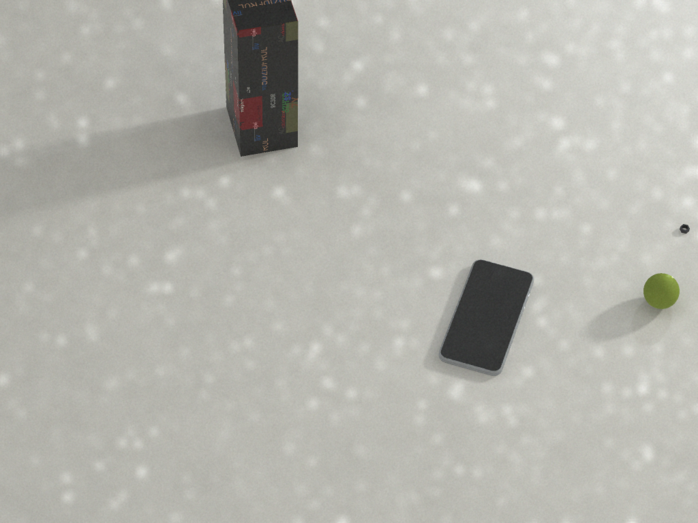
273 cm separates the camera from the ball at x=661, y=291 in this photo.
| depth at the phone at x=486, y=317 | 274 cm |
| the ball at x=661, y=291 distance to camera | 273 cm |
